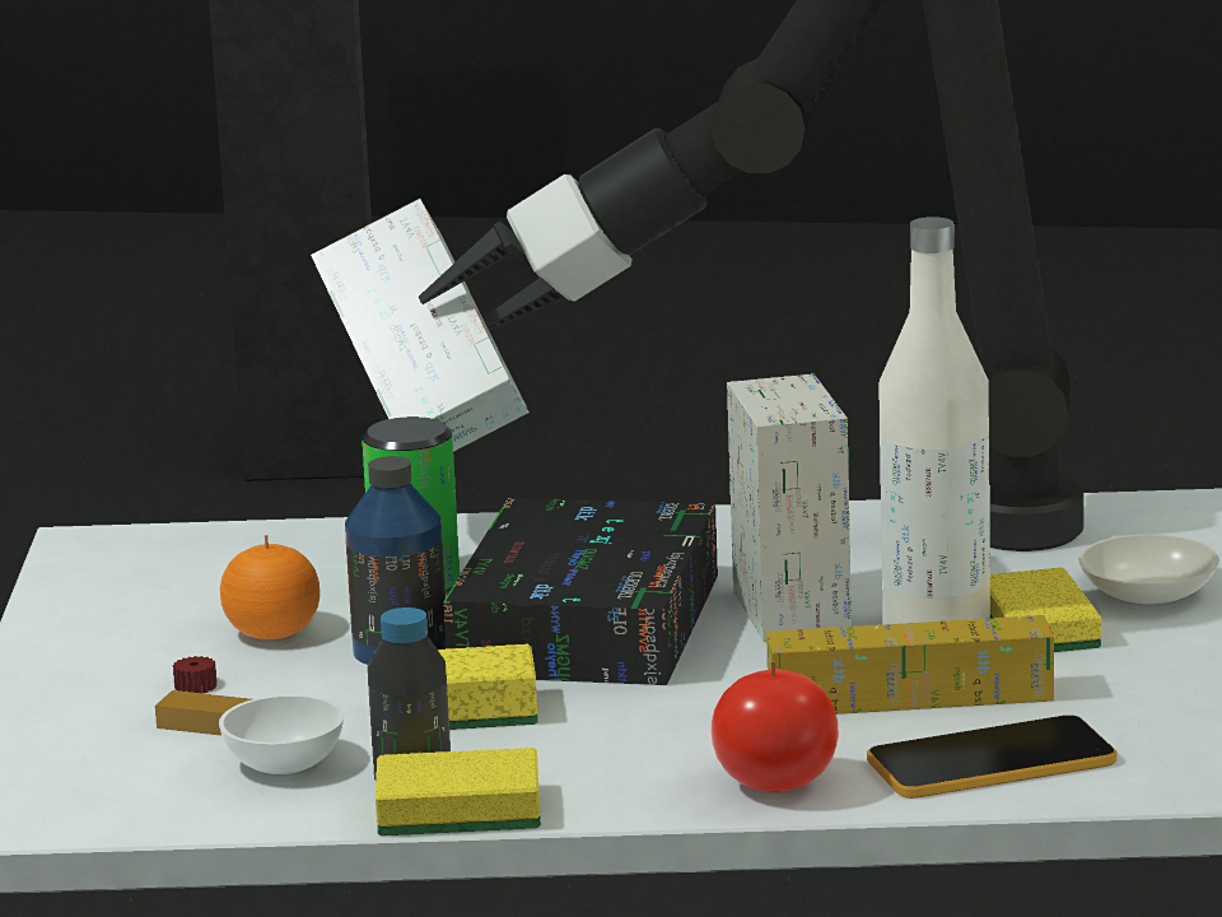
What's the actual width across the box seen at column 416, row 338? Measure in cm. Looks like 9 cm.
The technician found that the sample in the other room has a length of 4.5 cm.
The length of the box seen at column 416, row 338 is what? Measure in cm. around 18 cm
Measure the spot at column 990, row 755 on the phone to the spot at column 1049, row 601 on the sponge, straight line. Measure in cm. approx 23 cm
